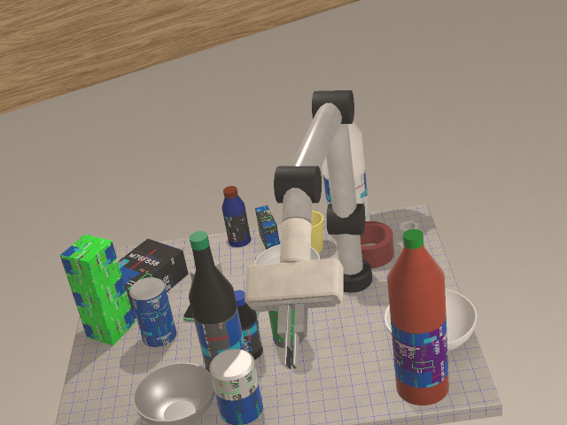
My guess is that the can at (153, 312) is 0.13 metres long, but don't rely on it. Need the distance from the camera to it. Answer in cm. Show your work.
Actual size: about 13.4 cm
Edges: (144, 278), (162, 346)
Apparent size = sqrt((162 - 144)^2 + (346 - 278)^2) = 70 px
Focal length: about 880 px
Depth = focal length * actual size / apparent size = 880 * 13.4 / 70 = 168.5 cm
